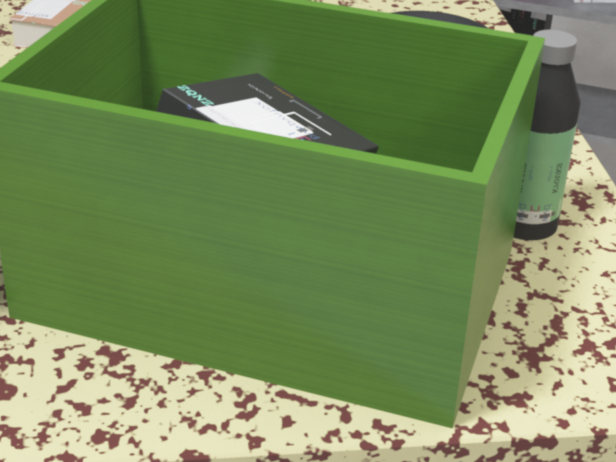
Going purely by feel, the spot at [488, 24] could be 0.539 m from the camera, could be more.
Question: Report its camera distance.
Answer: 1.185 m

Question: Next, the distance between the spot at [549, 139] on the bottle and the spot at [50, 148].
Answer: 0.35 m

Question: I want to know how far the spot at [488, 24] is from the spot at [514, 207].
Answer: 0.46 m

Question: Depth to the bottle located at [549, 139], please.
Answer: 0.796 m

